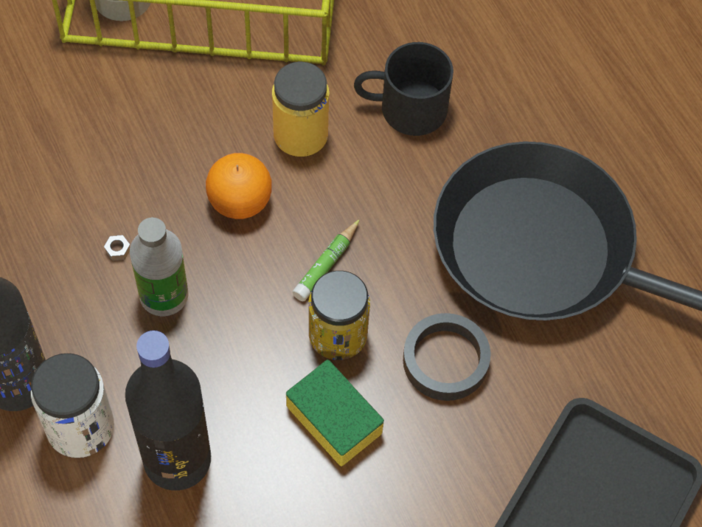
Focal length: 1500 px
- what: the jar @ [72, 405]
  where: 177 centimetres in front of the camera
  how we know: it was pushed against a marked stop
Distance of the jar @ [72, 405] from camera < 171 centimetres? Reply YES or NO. NO.
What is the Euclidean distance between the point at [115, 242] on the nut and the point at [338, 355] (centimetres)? It comes to 35 centimetres.
